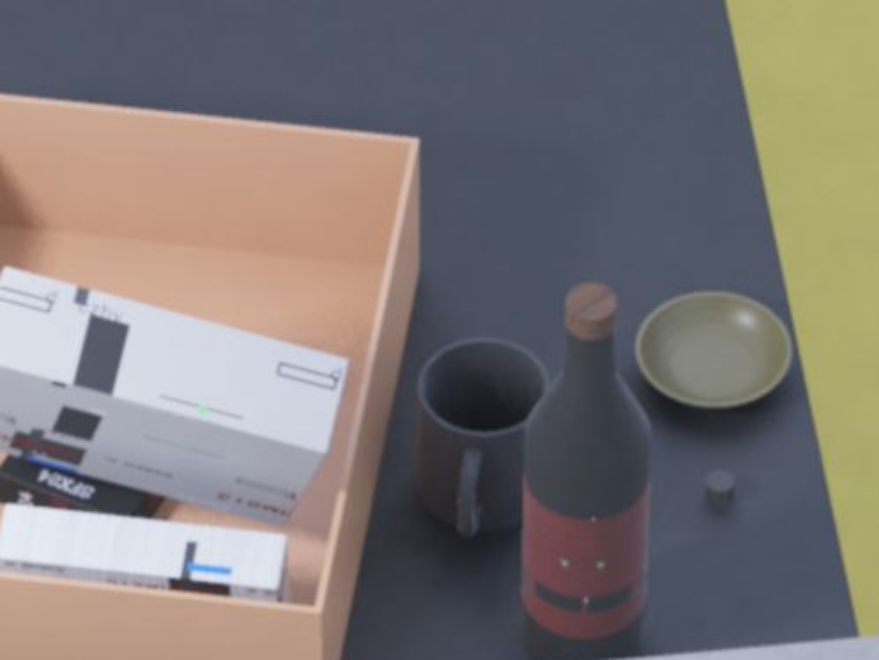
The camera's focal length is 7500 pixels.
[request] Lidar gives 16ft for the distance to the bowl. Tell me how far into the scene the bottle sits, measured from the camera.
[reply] 15ft
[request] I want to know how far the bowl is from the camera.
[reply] 16ft
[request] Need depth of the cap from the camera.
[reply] 15.7ft
